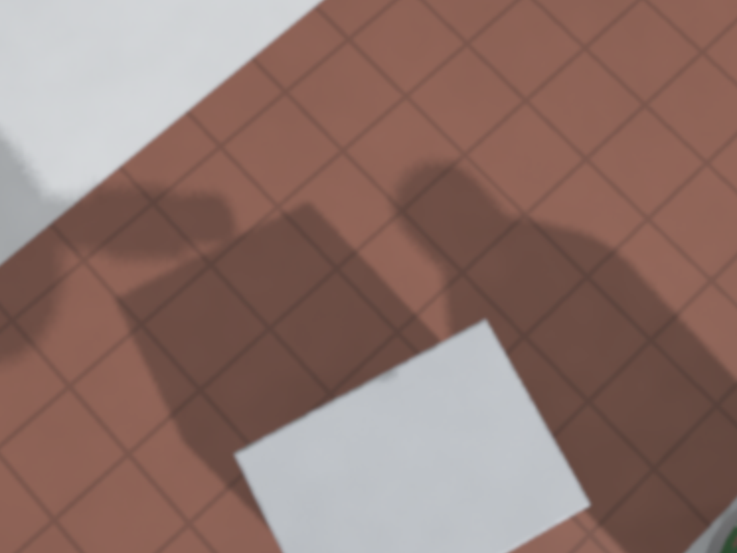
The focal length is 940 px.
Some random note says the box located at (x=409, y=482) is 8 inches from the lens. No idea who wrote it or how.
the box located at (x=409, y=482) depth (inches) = 9
